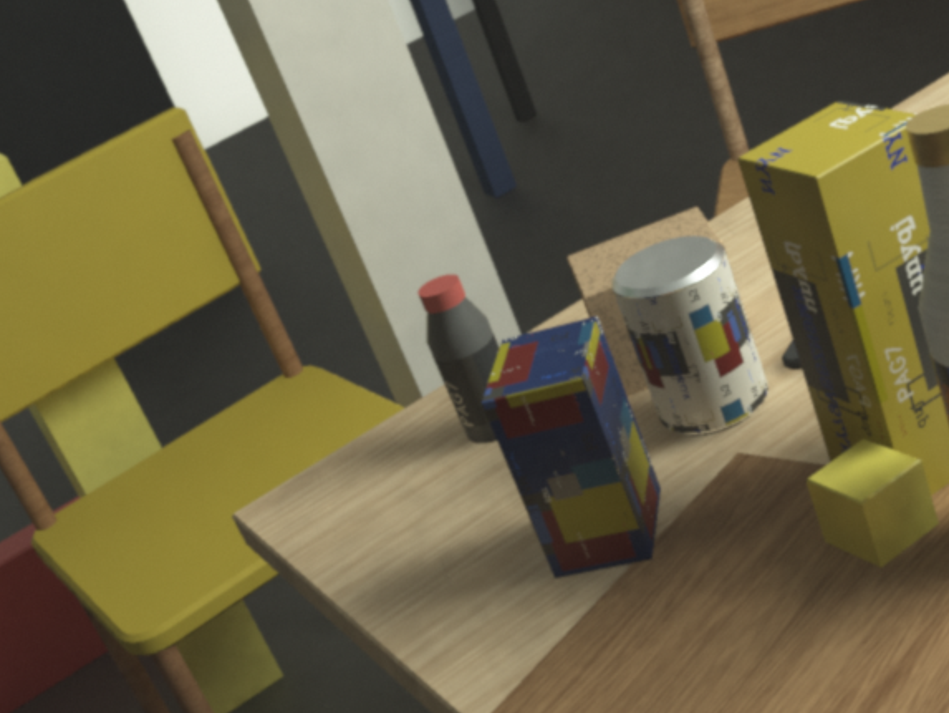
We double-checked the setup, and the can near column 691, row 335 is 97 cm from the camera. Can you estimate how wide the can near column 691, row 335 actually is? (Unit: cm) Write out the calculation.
Distance ≈ 97.0 cm (as stated)
Edges: (636, 354), (746, 318)
Apparent size = sqrt((746 - 636)^2 + (354 - 318)^2) = 116 px
Focal length ≈ 1550 px
Actual size = distance * apparent size / focal length = 97.0 * 116 / 1550 = 7.3 cm
